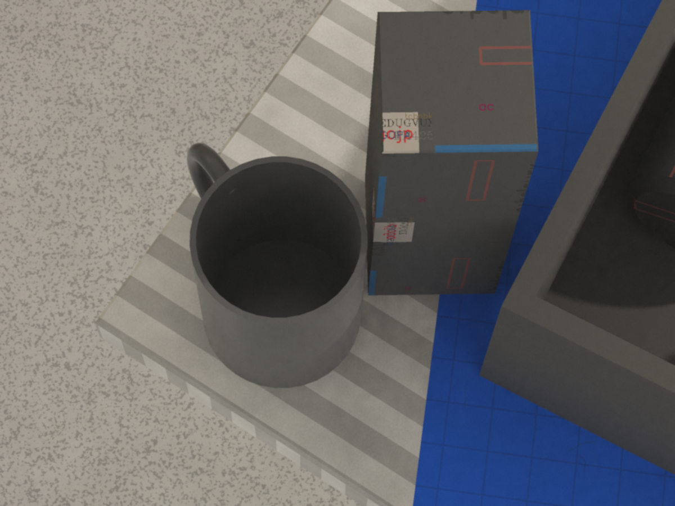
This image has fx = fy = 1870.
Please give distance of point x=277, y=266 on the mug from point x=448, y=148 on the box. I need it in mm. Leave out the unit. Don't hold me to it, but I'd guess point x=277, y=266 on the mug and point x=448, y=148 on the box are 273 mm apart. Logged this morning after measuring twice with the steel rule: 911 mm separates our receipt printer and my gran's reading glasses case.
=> 211
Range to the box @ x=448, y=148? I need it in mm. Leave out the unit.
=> 800
